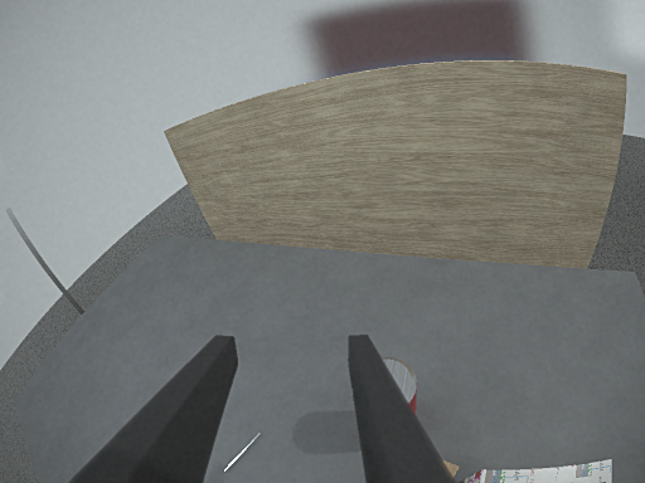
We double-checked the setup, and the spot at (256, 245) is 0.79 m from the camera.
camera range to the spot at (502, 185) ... 0.63 m
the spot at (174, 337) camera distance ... 0.57 m
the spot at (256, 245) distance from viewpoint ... 0.79 m
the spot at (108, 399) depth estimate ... 0.45 m
